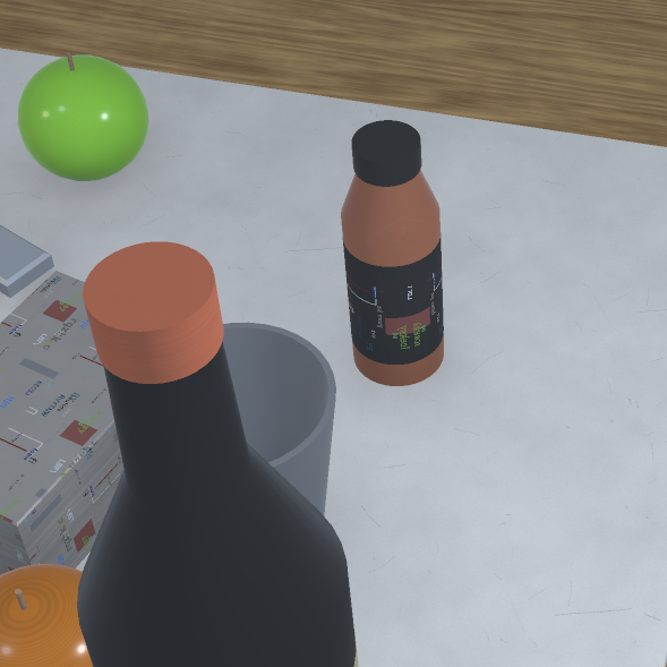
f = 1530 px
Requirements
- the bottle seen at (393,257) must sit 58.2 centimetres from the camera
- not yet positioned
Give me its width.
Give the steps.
Depth ≈ 69.0 cm
Edges: (344, 254), (441, 251)
Size in the image = sqrt((441 - 344)^2 + (254 - 251)^2) = 97 px
Actual size = depth * size in the image / focal length = 69.0 * 97 / 1530 = 4.4 cm
